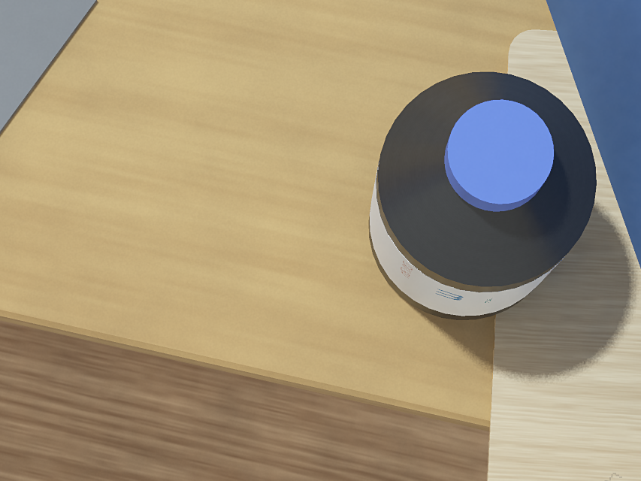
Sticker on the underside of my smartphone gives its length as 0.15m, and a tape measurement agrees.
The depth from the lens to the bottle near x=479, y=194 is 0.53m.
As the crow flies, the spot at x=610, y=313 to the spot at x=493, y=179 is 0.15m.
